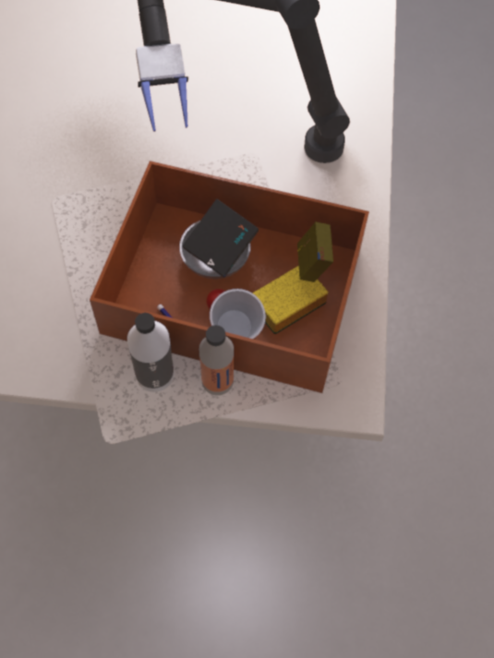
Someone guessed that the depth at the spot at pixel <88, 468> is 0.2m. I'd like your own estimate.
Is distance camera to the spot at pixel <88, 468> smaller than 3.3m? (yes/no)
Yes.
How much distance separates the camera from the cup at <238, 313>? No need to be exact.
~1.5m.
